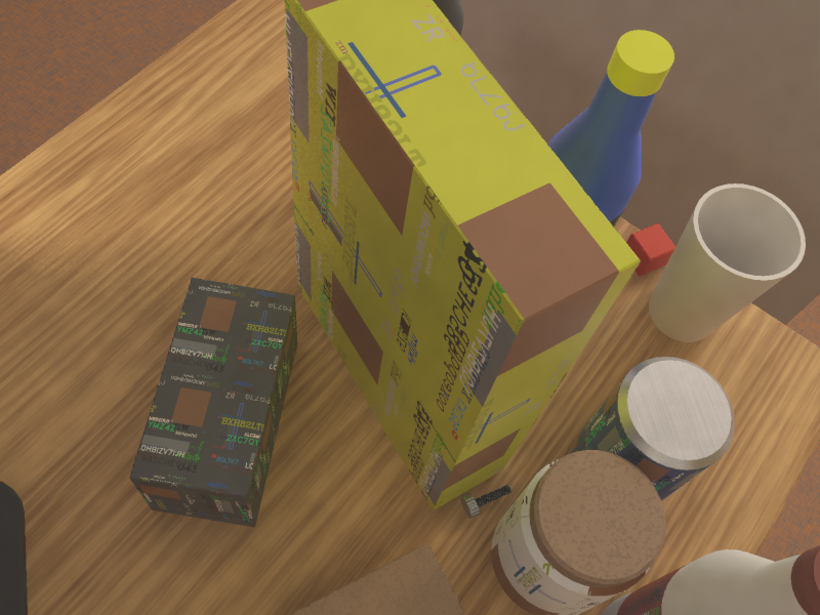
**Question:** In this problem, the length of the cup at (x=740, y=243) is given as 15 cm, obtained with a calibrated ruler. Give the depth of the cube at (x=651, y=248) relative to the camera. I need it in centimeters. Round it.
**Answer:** 78 cm

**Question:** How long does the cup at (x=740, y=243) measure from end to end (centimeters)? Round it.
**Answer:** 15 cm

